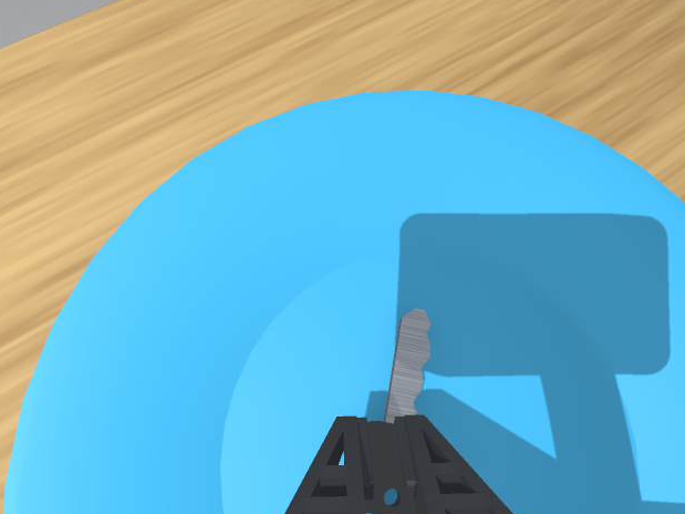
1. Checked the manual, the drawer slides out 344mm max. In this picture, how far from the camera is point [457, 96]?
Point [457, 96] is at a depth of 142mm.
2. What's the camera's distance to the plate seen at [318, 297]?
The depth at the plate seen at [318, 297] is 137mm.
